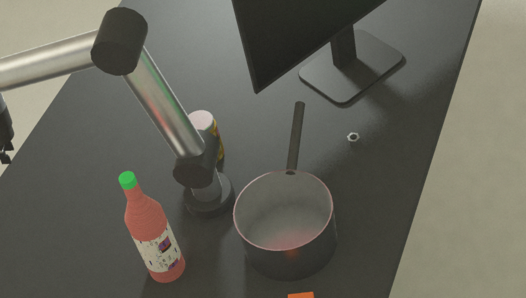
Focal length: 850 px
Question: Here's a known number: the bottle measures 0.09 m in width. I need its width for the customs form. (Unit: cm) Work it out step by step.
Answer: Real size ≈ 9.0 cm, as given
Answer: 9.0 cm
